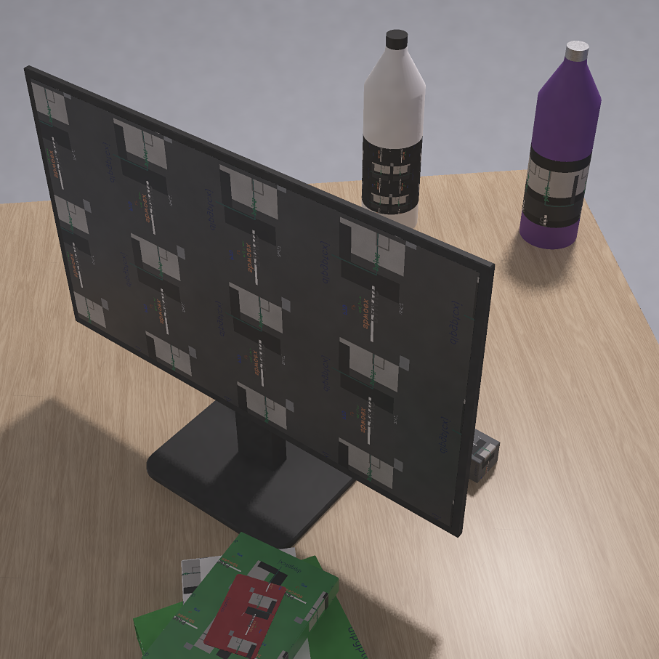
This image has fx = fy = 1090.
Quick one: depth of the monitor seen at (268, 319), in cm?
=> Approx. 112.1 cm.
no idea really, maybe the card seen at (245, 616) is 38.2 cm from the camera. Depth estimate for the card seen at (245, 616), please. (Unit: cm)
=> Approx. 106.7 cm.
